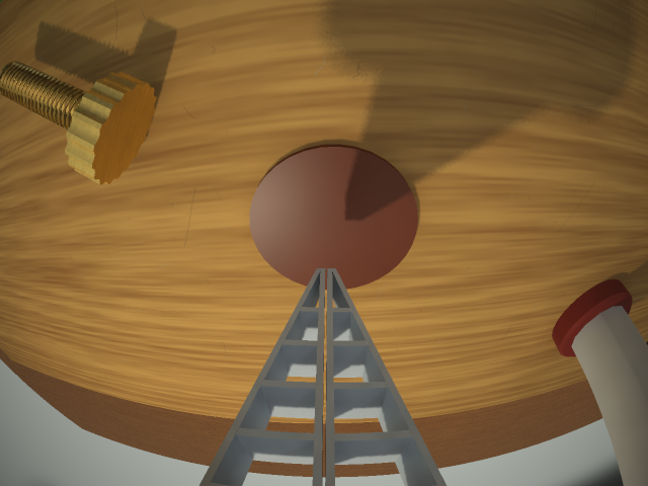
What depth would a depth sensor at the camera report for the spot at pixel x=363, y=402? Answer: 83 mm
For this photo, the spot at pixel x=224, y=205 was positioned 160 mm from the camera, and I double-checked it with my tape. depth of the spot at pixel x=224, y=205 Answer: 160 mm
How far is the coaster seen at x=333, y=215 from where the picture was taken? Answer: 157 mm
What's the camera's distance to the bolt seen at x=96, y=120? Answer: 86 mm
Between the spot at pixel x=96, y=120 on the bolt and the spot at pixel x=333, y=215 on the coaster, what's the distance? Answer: 119 mm
